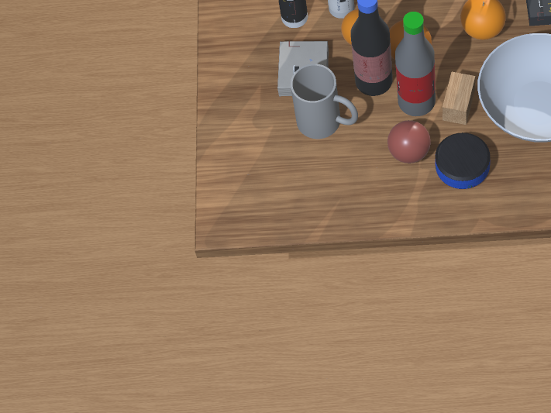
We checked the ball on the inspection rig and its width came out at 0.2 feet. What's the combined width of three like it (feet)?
0.6 feet
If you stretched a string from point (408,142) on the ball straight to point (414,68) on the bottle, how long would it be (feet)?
around 0.4 feet
